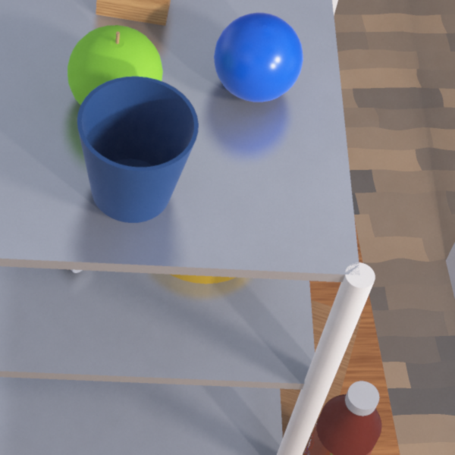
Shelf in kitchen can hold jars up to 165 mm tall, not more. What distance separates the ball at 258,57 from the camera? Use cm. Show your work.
True size ~ 6.6 cm
Endpoints: (214, 57), (302, 57)
Size in pixels = 302 - 214 = 88 px
Focal length ~ 1250 px
Distance = focal length * true size / size in pixels = 1250 * 6.6 / 88 = 93.8 cm
